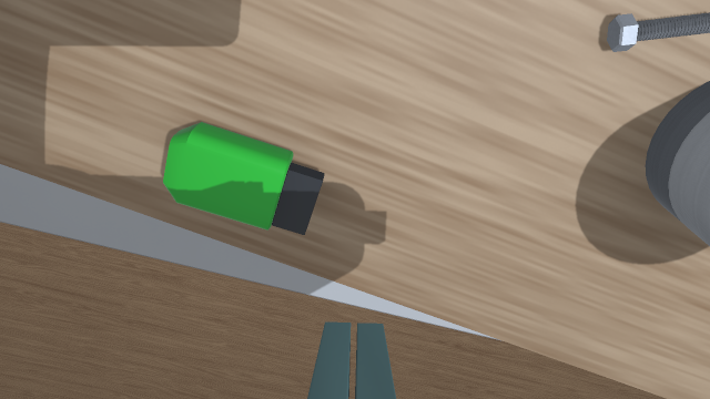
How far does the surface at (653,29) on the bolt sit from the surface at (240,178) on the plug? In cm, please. 13.5cm.
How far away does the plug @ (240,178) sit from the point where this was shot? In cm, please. 15.9cm.
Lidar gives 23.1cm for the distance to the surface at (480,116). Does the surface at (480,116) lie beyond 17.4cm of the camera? Yes.
